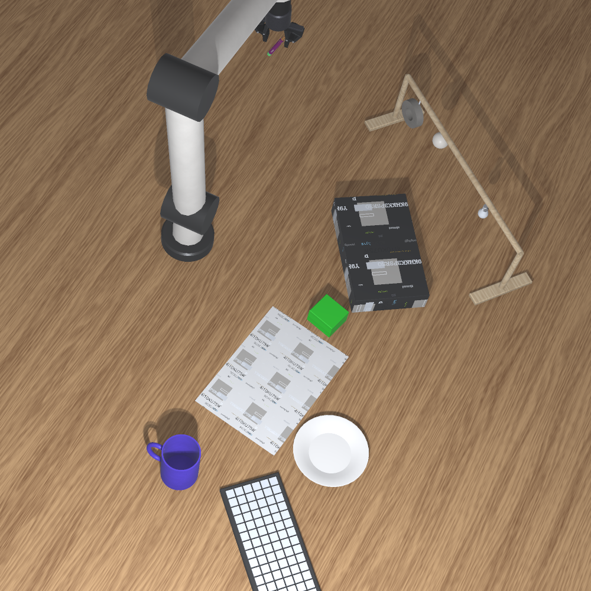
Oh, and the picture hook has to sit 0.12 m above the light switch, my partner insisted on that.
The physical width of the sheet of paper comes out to 0.21 m.
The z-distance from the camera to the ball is 2.75 m.
